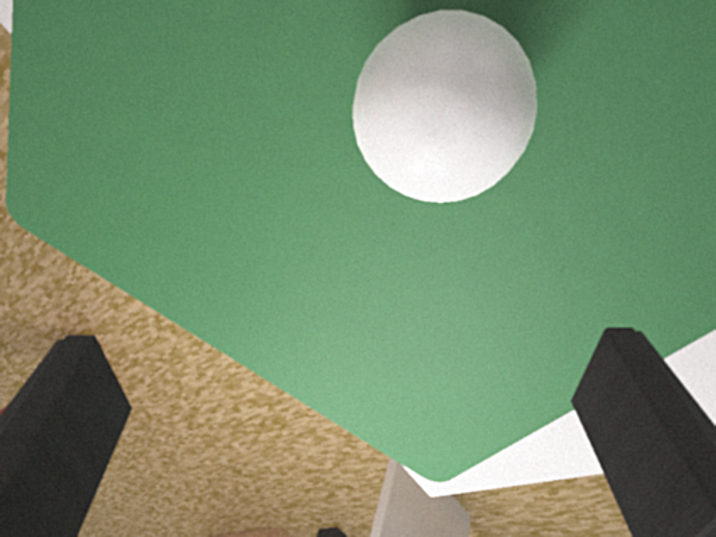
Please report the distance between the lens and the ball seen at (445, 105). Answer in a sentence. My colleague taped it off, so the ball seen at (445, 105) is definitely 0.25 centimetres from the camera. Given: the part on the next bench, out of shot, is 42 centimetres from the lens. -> I think there's been a mix-up: it looks like 14 centimetres, not 0.25 centimetres.
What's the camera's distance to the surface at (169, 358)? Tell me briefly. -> 162.4 centimetres from the camera.
